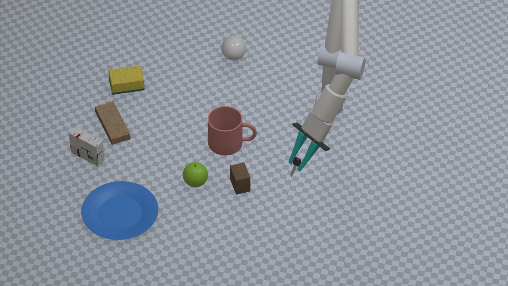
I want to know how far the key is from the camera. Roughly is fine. roughly 13 feet
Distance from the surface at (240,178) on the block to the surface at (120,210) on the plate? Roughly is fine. roughly 1 foot
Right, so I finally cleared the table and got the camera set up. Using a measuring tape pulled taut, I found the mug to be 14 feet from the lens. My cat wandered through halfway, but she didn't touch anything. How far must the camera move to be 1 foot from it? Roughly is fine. 13 feet
